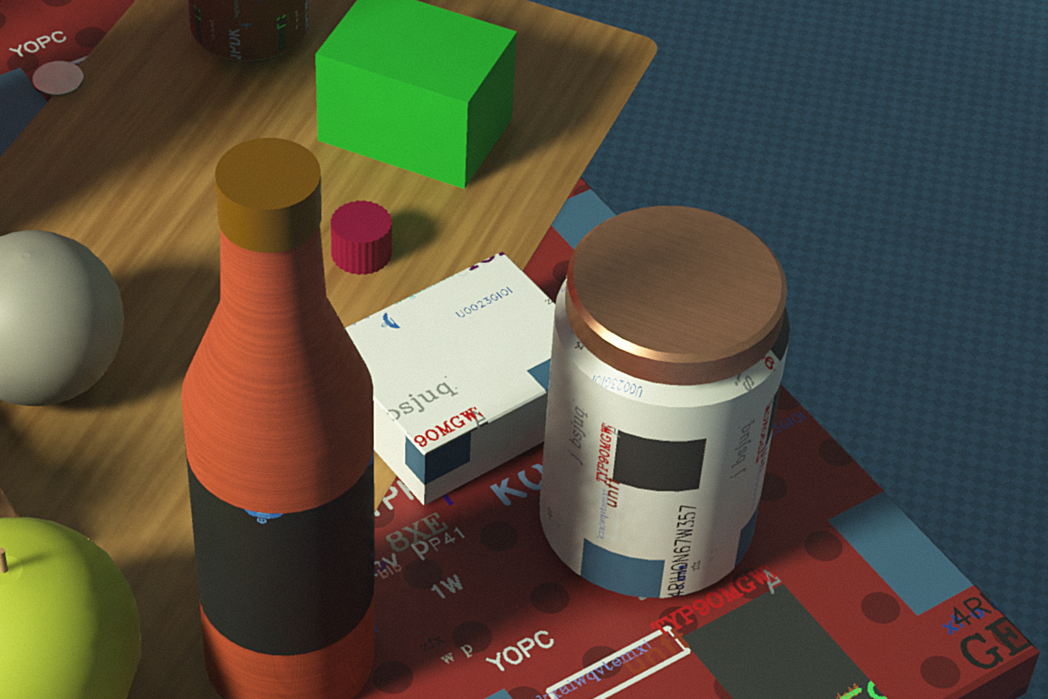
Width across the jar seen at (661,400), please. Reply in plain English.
The width of the jar seen at (661,400) is 78 millimetres.
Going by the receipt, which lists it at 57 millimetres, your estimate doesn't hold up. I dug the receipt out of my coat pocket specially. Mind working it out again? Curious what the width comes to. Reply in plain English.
The jar seen at (661,400) measures 57 millimetres across.
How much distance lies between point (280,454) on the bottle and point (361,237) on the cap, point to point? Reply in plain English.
Taking depth into account, point (280,454) on the bottle and point (361,237) on the cap are 186 millimetres apart.
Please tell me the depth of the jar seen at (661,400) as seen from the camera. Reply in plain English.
The distance between the lens and the jar seen at (661,400) is 584 millimetres.
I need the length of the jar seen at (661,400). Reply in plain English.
Along its longest axis, the jar seen at (661,400) measures 105 millimetres.
